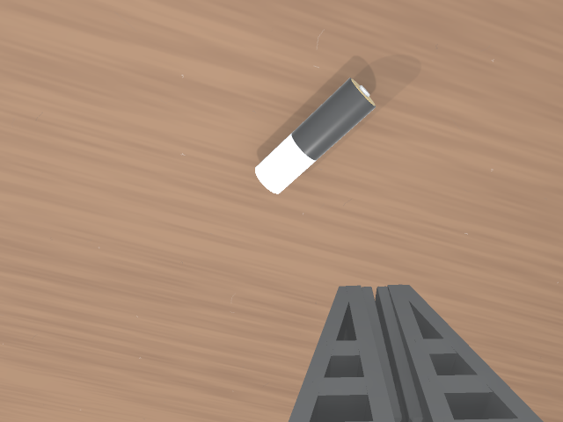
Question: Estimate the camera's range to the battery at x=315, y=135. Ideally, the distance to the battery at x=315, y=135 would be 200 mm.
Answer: Roughly 210 mm.

